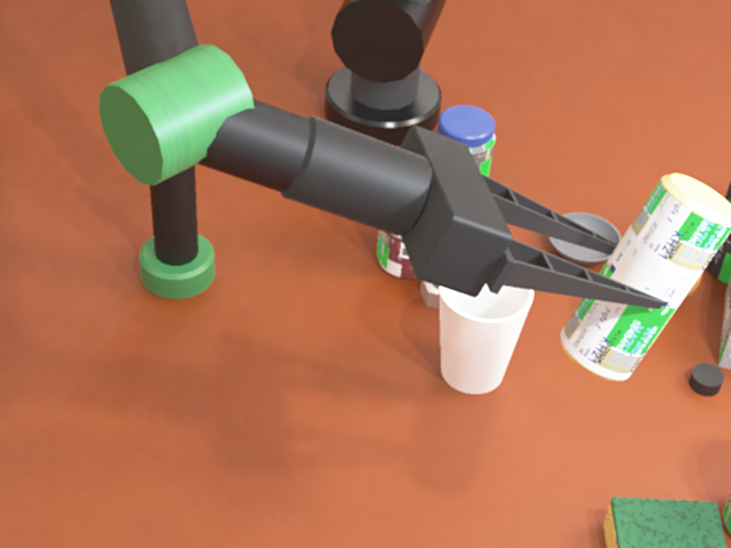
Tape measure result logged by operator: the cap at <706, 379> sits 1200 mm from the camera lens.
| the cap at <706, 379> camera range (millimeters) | 1200 |
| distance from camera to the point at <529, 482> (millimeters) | 1116 |
